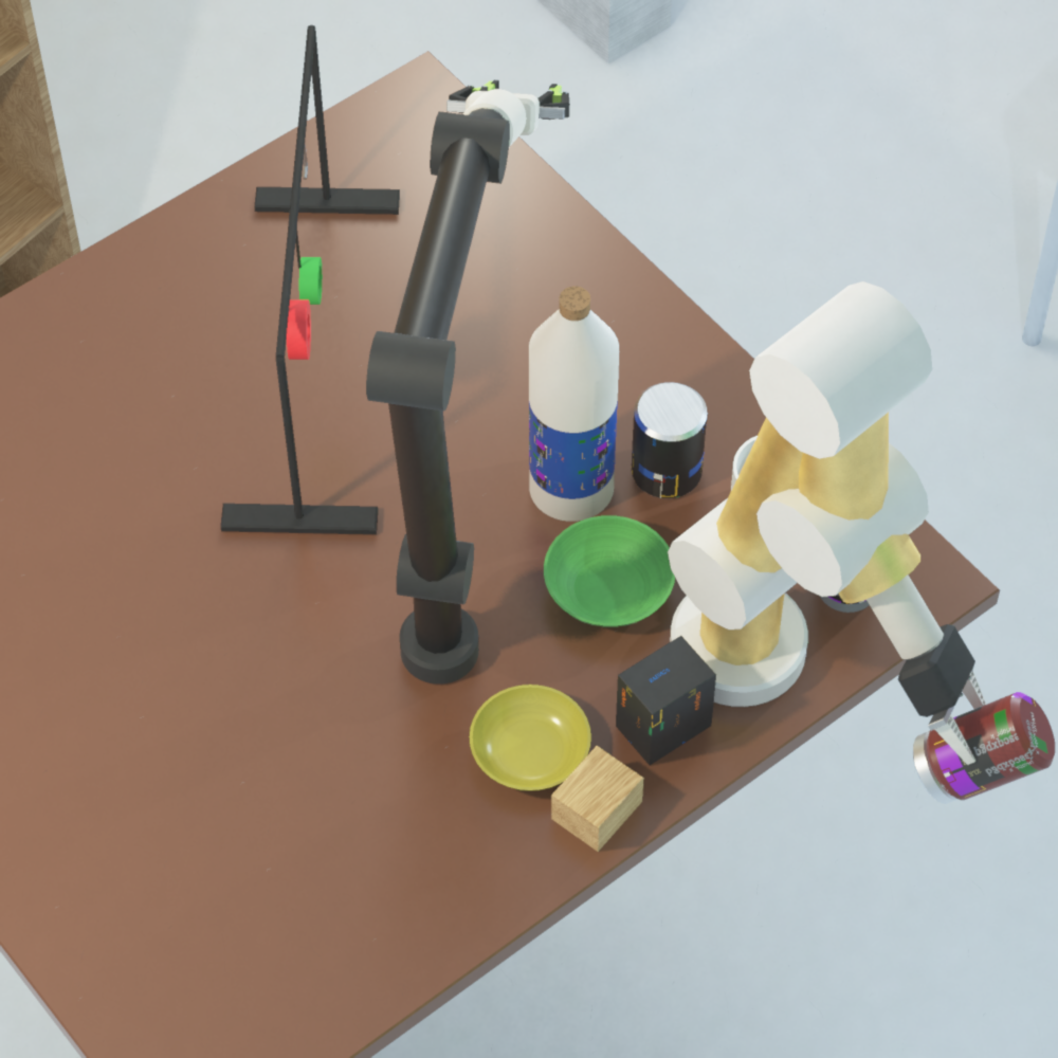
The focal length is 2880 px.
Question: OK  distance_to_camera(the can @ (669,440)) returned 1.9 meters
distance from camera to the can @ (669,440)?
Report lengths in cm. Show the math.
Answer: Depth ≈ 190.0 cm (from the question)
So the depth is 190.0 cm.
